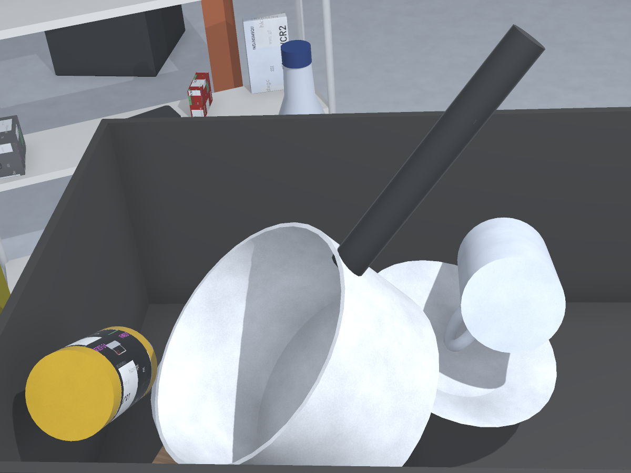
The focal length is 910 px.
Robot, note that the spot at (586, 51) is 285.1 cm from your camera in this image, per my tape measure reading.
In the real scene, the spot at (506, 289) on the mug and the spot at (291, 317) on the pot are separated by 16.3 cm, point to point.
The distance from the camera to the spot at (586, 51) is 285.1 cm.
